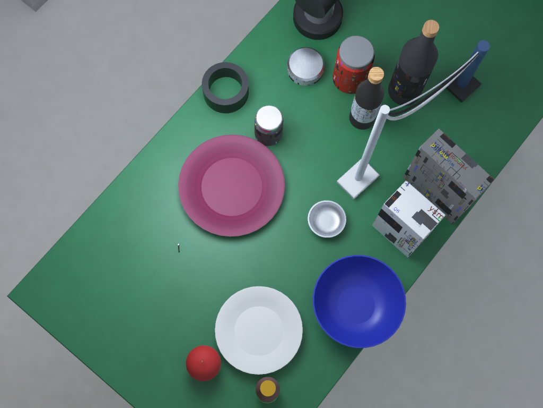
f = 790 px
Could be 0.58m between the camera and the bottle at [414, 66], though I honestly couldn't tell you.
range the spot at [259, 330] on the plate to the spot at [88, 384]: 1.1m
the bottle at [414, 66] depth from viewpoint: 1.65m
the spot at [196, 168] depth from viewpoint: 1.77m
